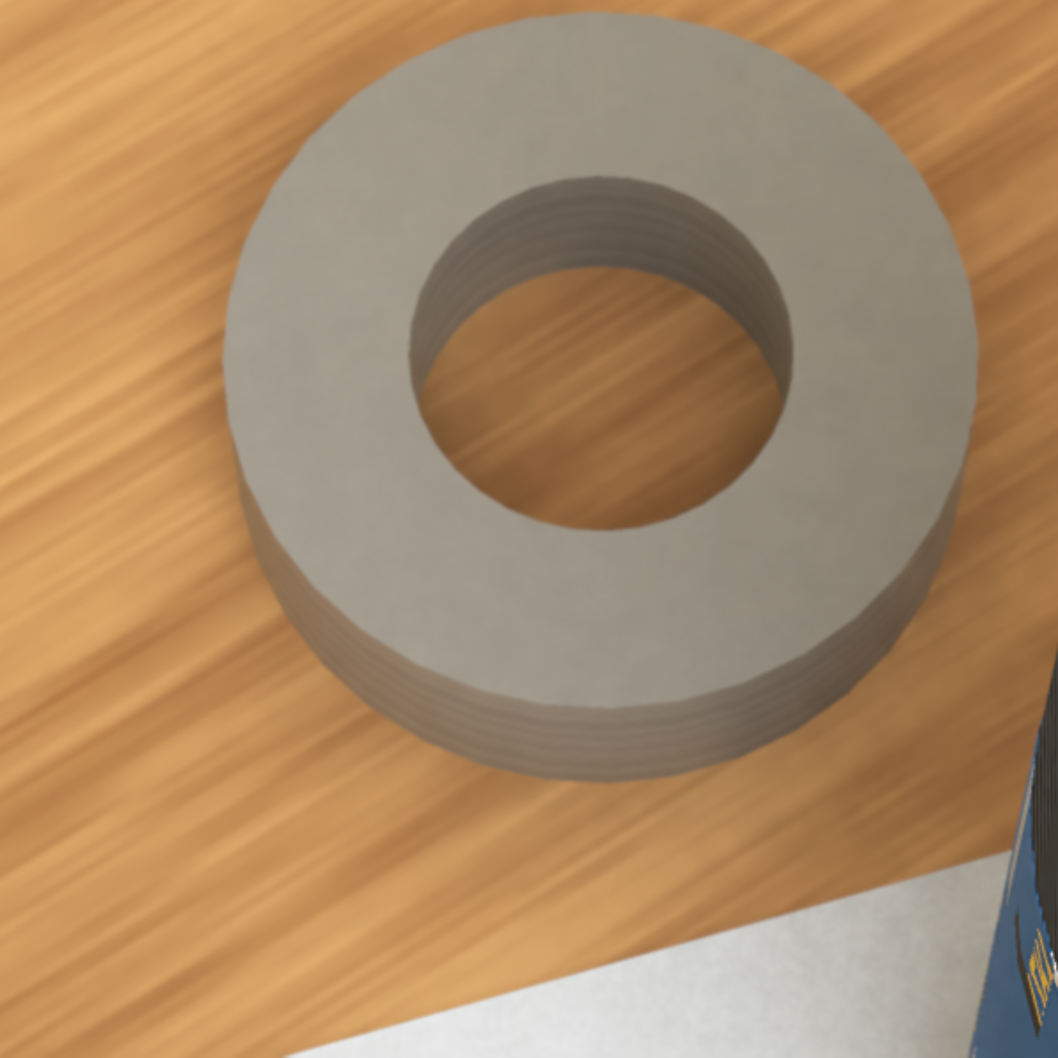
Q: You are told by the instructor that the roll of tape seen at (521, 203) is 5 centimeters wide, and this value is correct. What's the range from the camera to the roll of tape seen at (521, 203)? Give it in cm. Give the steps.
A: True size = 5.0 cm (as stated)
Edges: (231, 434), (977, 360)
Size in the image = sqrt((977 - 231)^2 + (434 - 360)^2) = 750 px
Focal length ≈ 5840 px
Depth = focal length * true size / size in the image = 5840 * 5.0 / 750 = 38.9 cm
